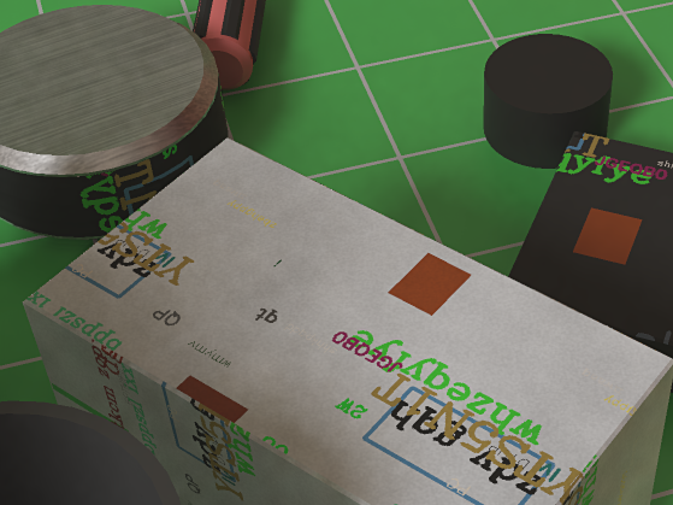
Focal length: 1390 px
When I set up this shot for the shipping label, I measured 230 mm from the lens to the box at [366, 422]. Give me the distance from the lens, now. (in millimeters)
230
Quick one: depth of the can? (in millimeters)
326
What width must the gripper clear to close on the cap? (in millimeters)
31
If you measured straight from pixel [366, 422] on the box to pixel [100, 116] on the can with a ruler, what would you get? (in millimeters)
136
